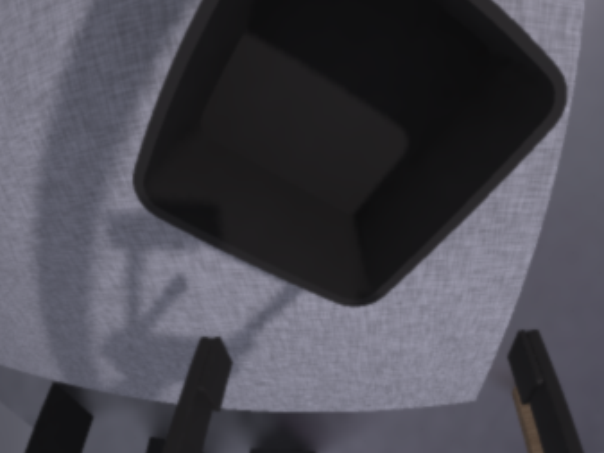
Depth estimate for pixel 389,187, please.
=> 23.3 cm.
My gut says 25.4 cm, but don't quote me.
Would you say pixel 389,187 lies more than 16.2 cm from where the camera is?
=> Yes.
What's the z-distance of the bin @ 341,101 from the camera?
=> 20.7 cm.
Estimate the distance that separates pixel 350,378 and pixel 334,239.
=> 24.6 cm.
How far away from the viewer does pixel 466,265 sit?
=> 27.8 cm.
